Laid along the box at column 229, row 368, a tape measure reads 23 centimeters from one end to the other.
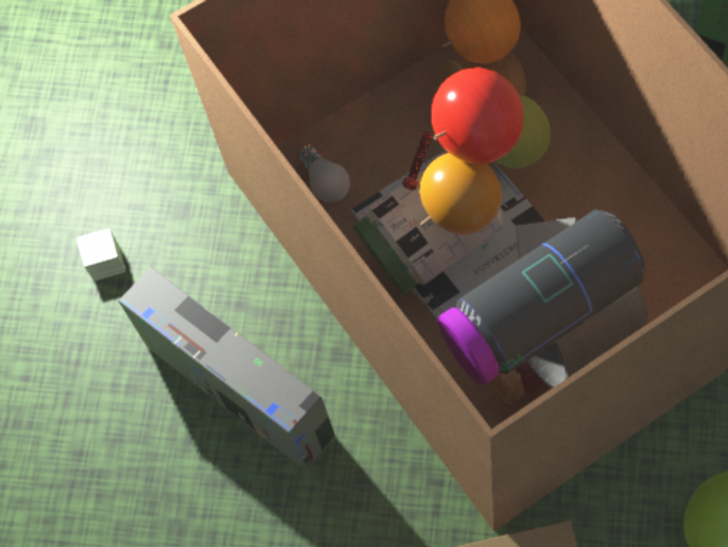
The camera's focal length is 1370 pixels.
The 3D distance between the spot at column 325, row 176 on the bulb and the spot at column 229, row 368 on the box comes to 25 centimeters.
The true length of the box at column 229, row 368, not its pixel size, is 23 centimeters.
